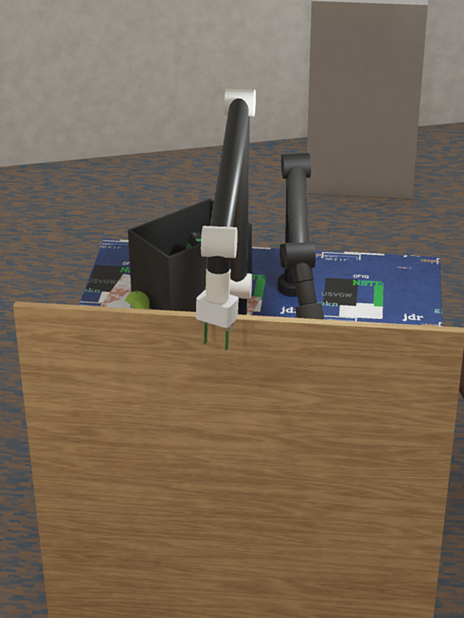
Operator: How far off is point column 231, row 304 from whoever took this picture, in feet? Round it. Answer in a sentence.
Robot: The camera is 10 ft from point column 231, row 304.
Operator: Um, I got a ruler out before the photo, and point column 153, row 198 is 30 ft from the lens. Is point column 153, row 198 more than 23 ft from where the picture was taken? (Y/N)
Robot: Y
